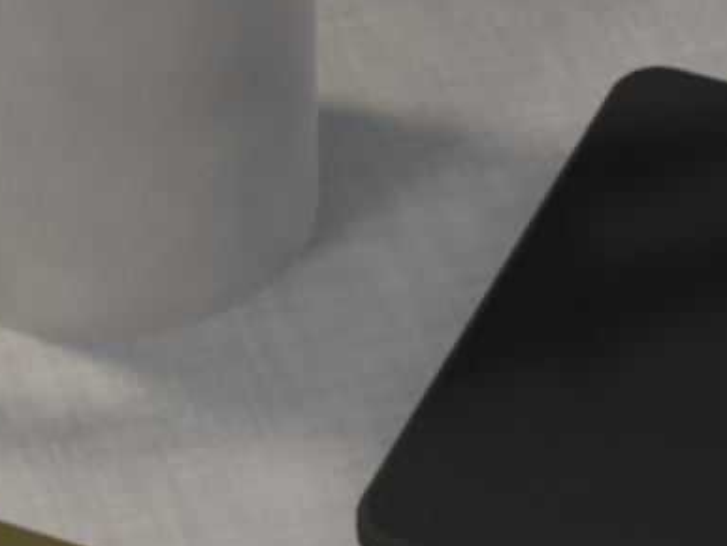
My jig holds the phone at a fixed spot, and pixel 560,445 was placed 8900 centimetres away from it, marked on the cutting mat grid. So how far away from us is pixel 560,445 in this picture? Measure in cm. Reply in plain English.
That 8900 centimetres doesn't fit this picture. I'd estimate 79.8 centimetres.
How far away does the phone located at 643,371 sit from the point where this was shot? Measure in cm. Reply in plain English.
Its depth is about 81.4 centimetres.
